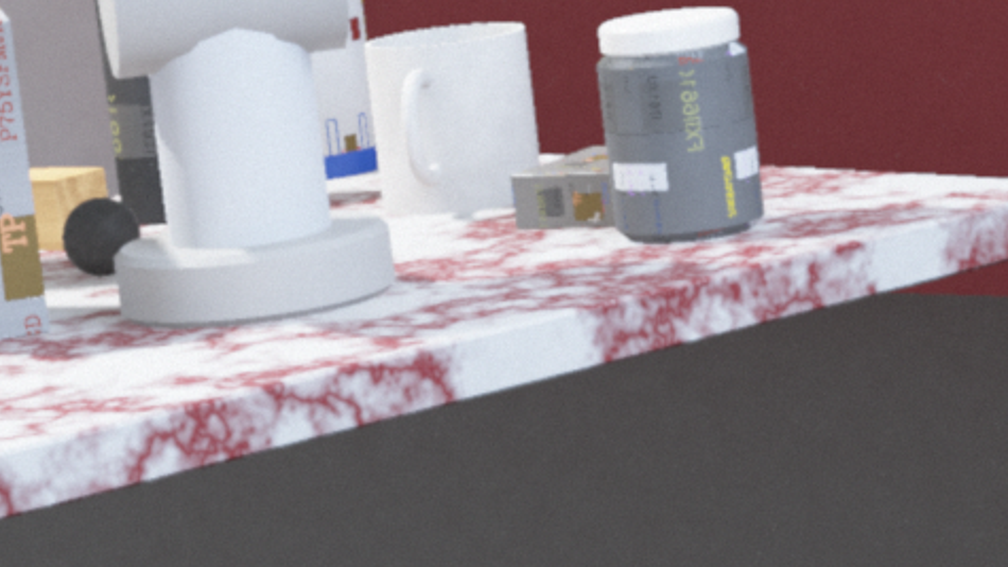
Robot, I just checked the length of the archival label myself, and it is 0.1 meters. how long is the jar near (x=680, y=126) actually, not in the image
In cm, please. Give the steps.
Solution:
Distance from the camera ≈ 233.9 cm
Edge pixels: (666, 11), (692, 241)
Size in pixels = sqrt((692 - 666)^2 + (241 - 11)^2) = 231 px
Focal length ≈ 4590 px
Real size = distance from the camera * size in pixels / focal length = 233.9 * 231 / 4590 = 11.8 cm
